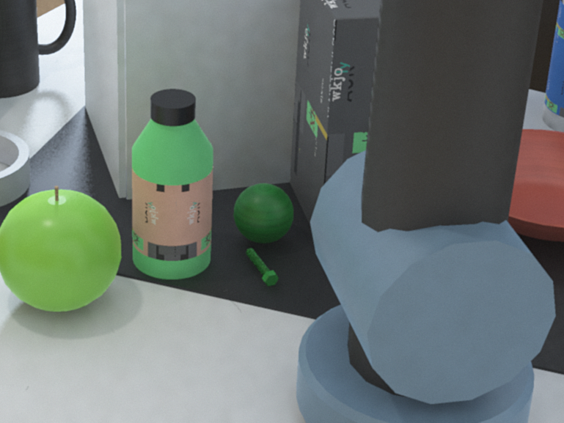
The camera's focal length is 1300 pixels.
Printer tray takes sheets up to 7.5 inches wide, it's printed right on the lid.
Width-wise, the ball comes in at 1.6 inches.
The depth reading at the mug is 43.7 inches.
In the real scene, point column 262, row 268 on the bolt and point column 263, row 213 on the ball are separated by 1.6 inches, point to point.
